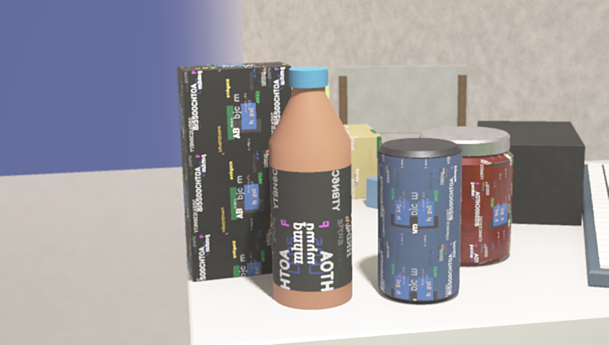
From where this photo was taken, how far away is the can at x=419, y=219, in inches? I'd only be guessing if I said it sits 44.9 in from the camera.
26.1 in

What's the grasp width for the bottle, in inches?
2.5 in

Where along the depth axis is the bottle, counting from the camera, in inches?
25.8 in

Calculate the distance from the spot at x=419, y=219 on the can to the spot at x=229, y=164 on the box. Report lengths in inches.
6.7 in

